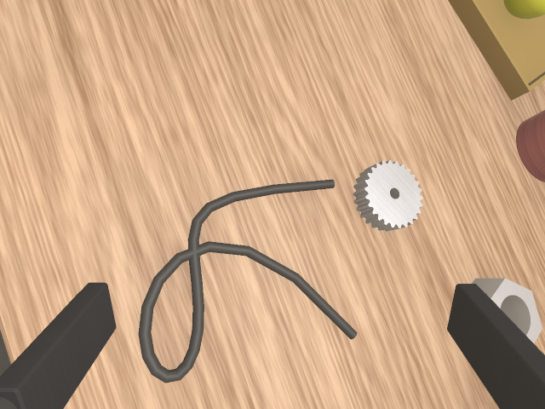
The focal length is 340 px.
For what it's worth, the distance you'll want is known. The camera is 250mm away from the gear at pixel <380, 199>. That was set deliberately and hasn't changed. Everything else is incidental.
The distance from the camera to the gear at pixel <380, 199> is 250mm.
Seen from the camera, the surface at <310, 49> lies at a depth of 277mm.
